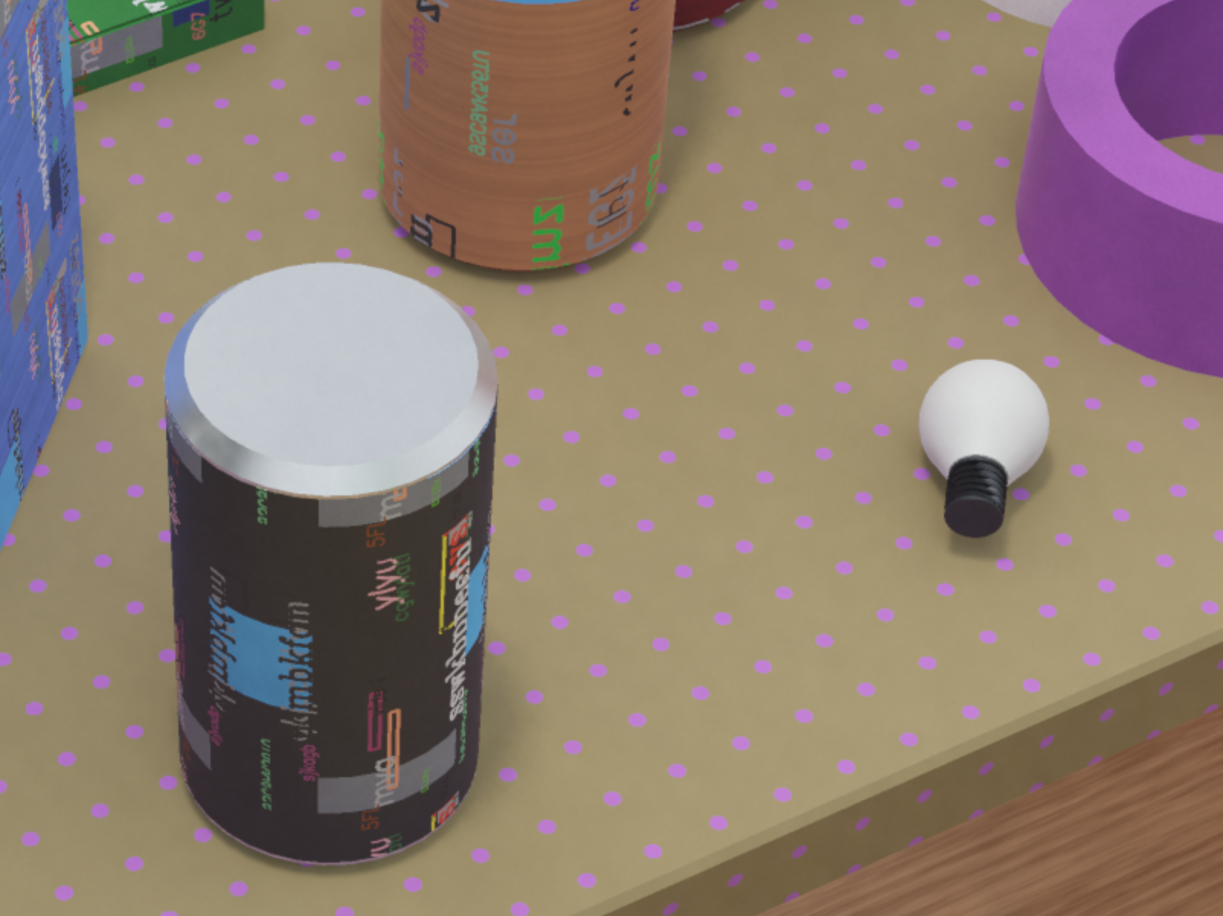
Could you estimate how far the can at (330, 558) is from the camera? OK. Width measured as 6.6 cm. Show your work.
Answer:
True size = 6.6 cm (your figure)
Edges: (173, 563), (487, 563)
Size in pixels = 487 - 173 = 314 px
Focal length ≈ 3590 px
Distance = focal length × true size / size in pixels = 3590 × 6.6 / 314 = 75.5 cm
